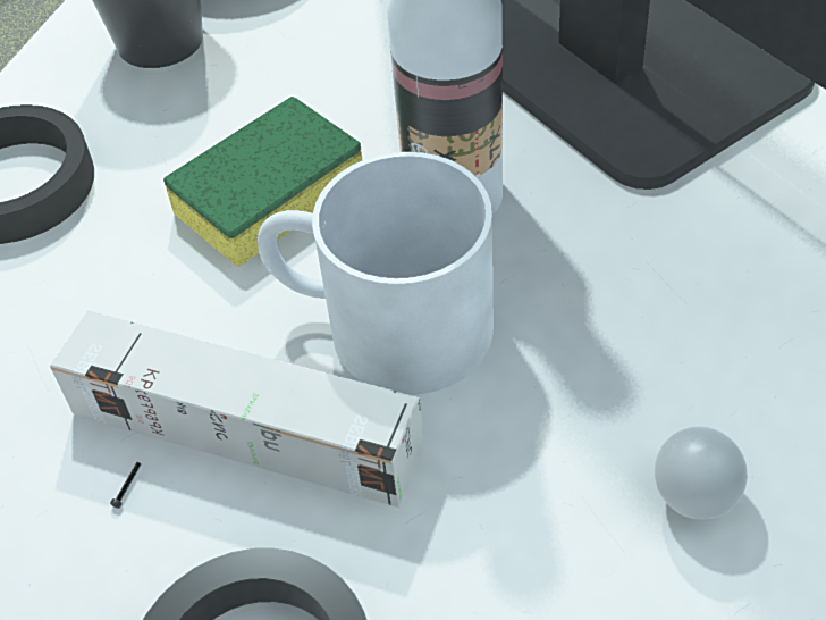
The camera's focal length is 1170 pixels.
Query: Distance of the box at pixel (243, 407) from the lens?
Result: about 55.4 cm
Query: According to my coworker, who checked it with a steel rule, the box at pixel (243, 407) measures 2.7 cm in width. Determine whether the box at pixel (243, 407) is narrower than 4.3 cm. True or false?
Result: true
